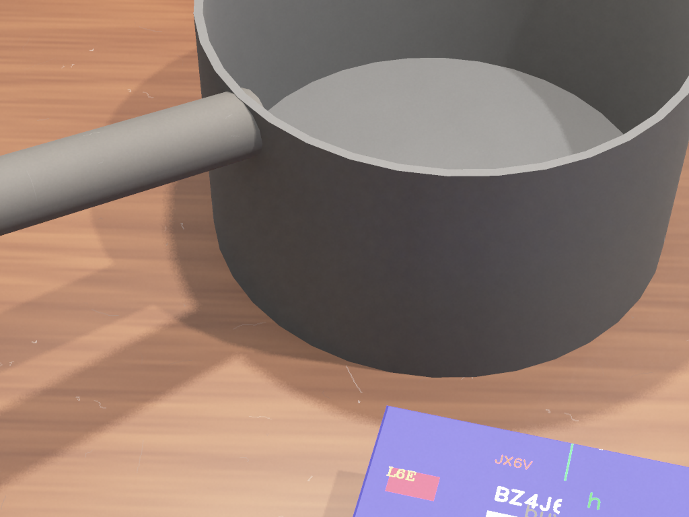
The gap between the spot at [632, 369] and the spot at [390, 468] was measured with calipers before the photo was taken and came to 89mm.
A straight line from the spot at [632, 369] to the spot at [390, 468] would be 89mm long.
